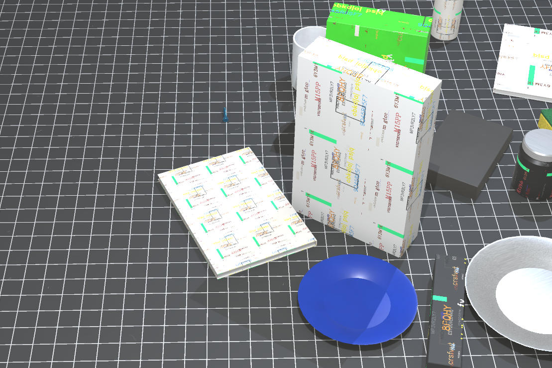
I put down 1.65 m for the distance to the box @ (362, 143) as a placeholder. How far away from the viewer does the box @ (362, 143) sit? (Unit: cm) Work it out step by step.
Real size ≈ 19.9 cm
Endpoints: (294, 136), (429, 158)
Size in pixels = sqrt((429 - 294)^2 + (158 - 136)^2) = 137 px
Focal length ≈ 1010 px
Distance = focal length * real size / size in pixels = 1010 * 19.9 / 137 = 146.7 cm
